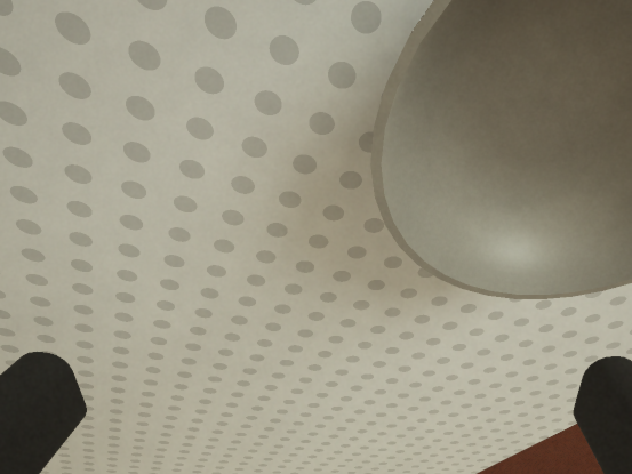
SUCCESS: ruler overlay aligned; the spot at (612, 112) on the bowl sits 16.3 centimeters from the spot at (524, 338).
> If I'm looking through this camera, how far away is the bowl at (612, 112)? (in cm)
about 13 cm
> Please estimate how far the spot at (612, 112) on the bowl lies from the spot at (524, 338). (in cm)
16.3 cm
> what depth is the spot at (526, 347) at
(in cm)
about 25.4 cm
